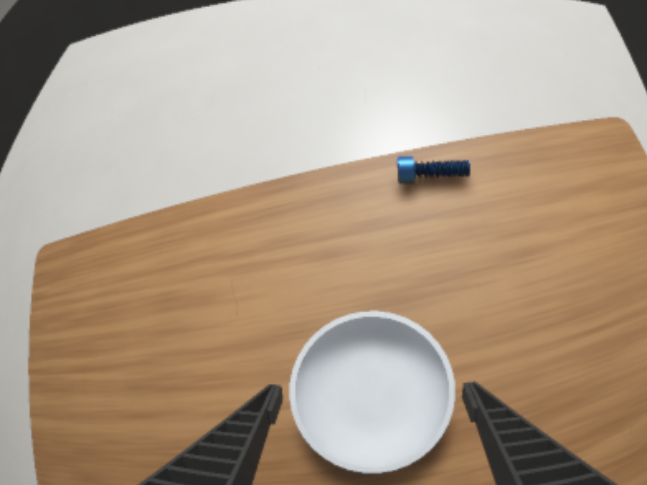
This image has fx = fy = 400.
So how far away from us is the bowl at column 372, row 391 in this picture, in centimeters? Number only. 21.3
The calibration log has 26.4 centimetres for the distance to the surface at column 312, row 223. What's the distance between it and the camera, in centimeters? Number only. 26.4
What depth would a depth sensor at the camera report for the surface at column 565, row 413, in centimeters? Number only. 18.6
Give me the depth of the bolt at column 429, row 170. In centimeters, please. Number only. 24.8
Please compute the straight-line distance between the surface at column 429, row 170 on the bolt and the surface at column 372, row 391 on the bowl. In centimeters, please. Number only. 14.2
